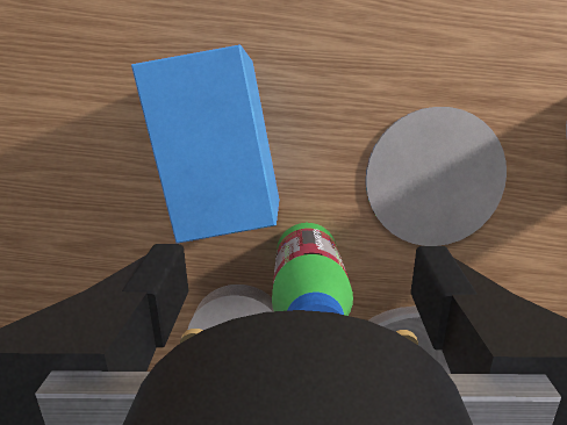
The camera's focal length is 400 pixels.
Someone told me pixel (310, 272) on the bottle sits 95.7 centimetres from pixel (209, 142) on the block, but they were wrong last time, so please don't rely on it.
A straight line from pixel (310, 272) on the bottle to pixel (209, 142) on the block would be 8.8 centimetres long.
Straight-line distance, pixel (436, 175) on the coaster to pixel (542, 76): 10 centimetres.
